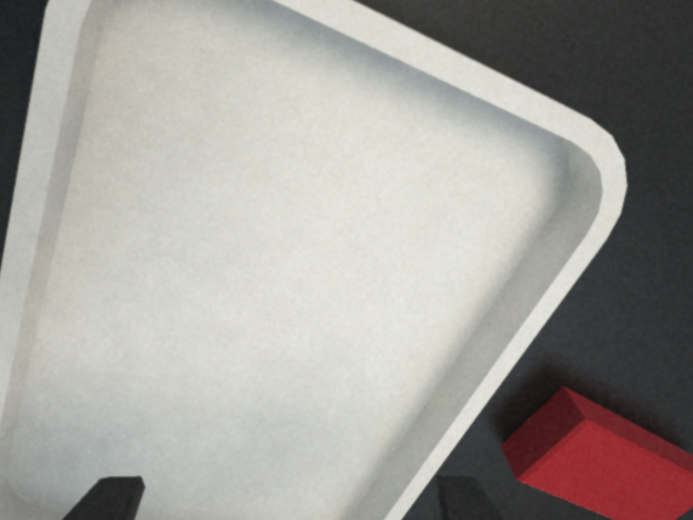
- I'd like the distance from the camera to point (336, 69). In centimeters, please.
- Approximately 12.1 cm.
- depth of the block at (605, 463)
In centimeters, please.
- Approximately 18.5 cm.
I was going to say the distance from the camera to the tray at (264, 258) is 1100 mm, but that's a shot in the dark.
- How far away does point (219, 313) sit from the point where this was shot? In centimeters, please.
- Approximately 15.1 cm.
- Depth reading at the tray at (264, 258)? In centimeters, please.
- Approximately 14.4 cm.
